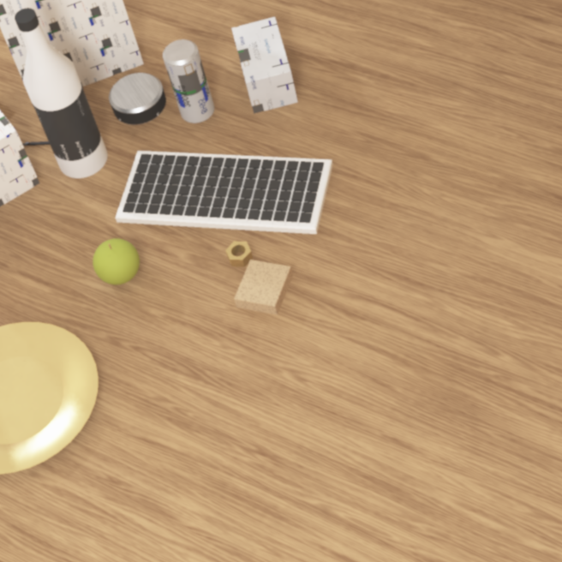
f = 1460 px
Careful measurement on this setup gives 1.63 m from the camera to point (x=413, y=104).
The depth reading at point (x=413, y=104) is 1.63 m.
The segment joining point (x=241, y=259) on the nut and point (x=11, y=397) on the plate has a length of 0.27 m.
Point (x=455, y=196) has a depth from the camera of 1.54 m.
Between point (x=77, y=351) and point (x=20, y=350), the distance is 0.06 m.
